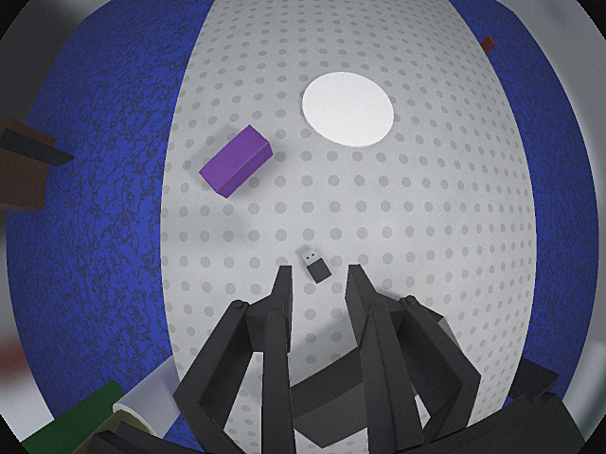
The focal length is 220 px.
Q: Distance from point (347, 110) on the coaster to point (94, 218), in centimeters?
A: 174.9 cm
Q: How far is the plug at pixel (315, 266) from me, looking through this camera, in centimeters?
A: 18.8 cm
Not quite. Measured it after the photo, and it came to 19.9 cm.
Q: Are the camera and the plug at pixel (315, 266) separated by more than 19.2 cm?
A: Yep
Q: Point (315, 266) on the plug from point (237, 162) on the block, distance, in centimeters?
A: 11.6 cm
